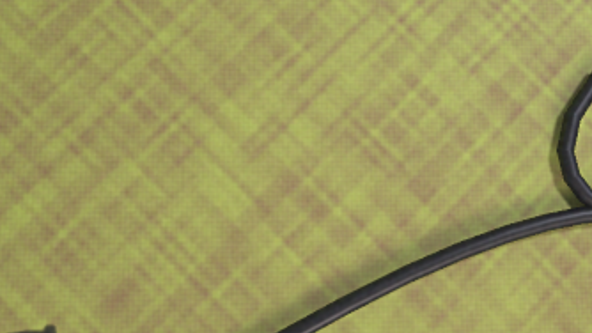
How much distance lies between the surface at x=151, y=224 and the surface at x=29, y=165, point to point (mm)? Around 33 mm, point to point.
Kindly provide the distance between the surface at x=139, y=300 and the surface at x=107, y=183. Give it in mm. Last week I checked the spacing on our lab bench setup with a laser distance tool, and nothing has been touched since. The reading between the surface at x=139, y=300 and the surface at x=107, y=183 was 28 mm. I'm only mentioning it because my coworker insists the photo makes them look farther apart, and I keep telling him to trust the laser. No need to estimate: it's 28 mm.
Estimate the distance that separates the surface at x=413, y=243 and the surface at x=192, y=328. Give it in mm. 55 mm
